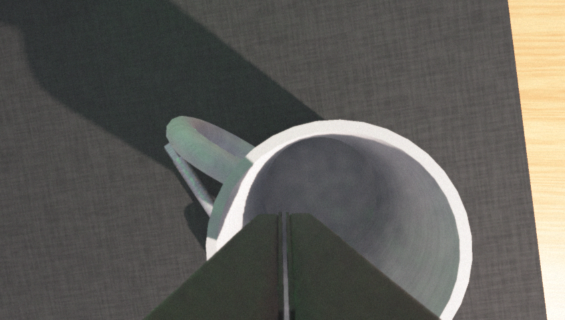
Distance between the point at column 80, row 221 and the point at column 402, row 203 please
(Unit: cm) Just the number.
19
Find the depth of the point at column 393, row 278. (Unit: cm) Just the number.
11.9
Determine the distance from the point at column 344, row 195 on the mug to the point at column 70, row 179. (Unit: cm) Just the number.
16.9
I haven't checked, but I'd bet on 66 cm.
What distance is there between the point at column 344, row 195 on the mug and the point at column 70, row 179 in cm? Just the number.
16.9
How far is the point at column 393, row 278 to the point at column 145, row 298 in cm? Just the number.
15.6
